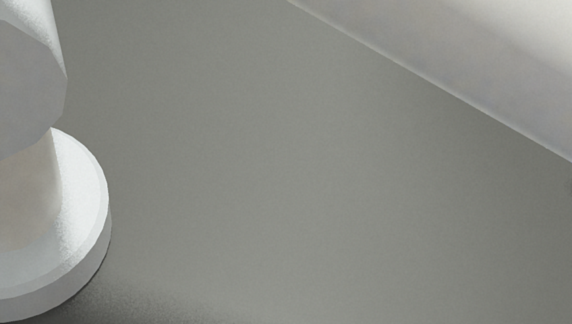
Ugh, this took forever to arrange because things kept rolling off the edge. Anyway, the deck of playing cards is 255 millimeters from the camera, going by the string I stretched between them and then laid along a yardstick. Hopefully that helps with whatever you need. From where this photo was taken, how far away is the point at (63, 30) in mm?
526 millimeters
